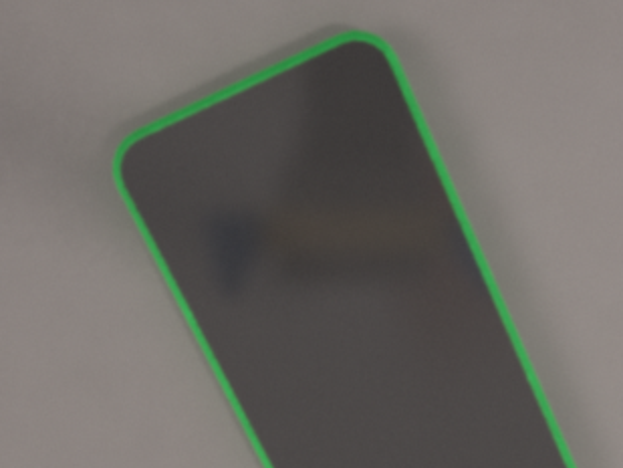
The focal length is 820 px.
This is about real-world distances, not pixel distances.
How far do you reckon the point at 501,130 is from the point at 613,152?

Roughly 0.027 metres.

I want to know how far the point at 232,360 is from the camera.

I'd estimate 0.19 metres.

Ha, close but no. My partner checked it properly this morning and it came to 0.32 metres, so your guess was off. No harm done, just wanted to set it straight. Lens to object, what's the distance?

From what you told me, 0.32 metres.

